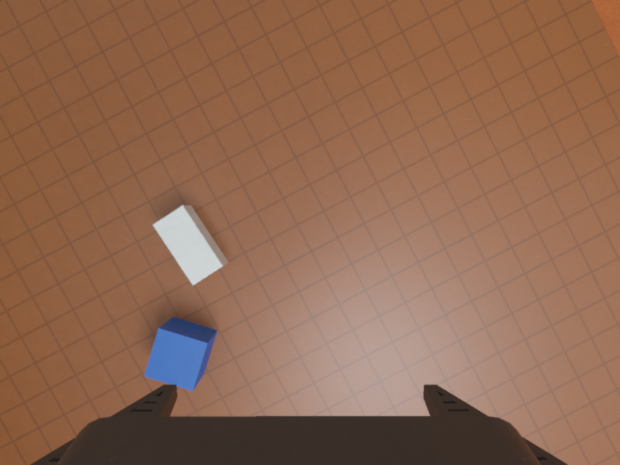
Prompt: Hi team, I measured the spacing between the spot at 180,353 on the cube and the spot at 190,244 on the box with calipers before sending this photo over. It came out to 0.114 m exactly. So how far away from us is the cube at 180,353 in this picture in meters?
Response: 0.485 m from the camera.

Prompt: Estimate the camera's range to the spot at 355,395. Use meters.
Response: That's 0.542 m.

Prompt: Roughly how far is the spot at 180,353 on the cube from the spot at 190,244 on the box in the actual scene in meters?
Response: I get 0.114 m.

